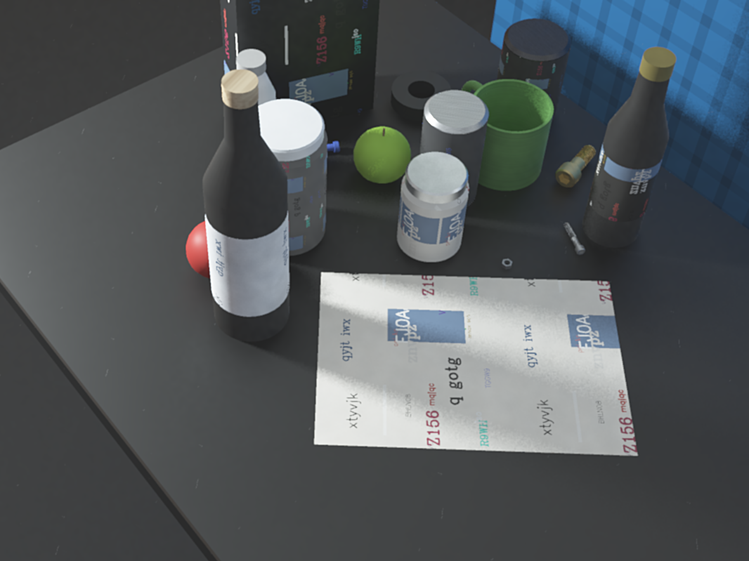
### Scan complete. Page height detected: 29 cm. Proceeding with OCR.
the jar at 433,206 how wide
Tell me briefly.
In reality, the jar at 433,206 is 6.6 cm wide.

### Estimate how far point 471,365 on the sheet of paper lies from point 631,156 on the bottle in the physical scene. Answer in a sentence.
The distance from point 631,156 on the bottle to point 471,365 on the sheet of paper is 25.7 cm.

